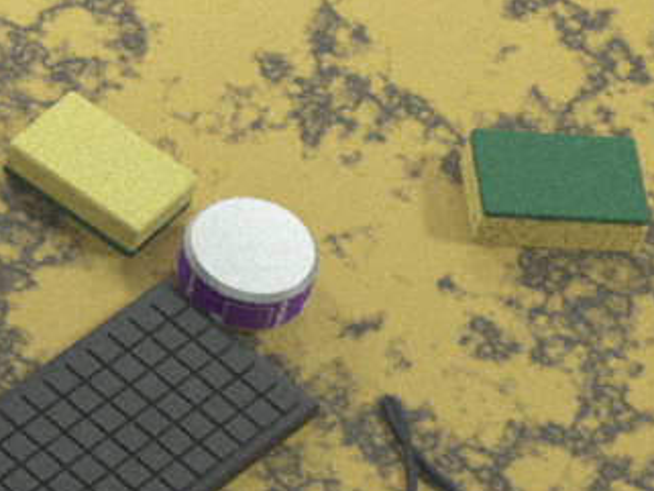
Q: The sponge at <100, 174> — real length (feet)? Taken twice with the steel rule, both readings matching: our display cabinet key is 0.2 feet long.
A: 0.4 feet
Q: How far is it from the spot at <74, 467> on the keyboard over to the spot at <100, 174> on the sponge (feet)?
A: 0.7 feet
